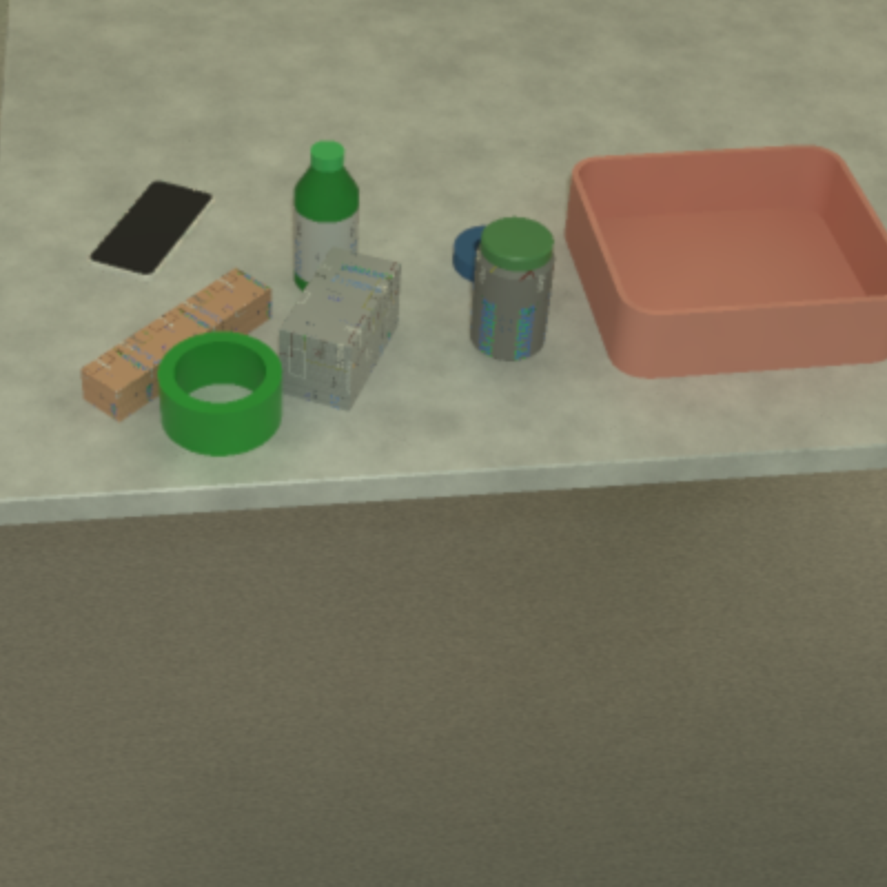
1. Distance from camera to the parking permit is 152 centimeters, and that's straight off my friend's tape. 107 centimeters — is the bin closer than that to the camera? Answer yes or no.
No.
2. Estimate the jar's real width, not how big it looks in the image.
6 centimeters.
